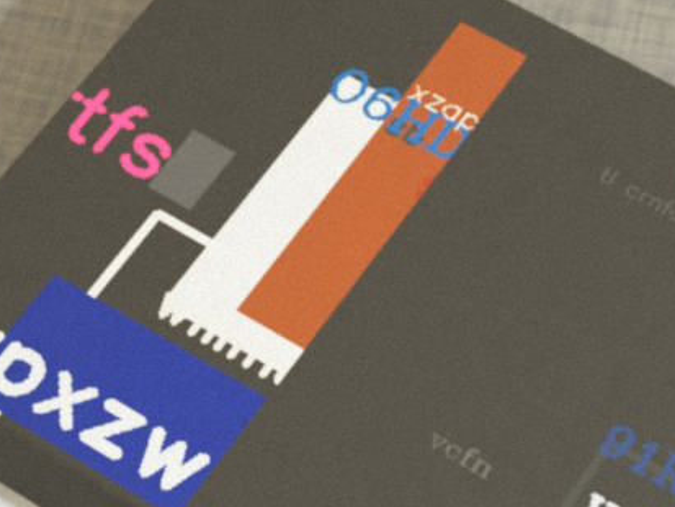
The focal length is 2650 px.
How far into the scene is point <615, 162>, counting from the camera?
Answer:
Maybe 0.568 m.
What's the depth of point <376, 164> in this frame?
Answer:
I'd say 0.569 m.
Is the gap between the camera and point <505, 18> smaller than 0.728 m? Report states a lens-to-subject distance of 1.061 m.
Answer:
no
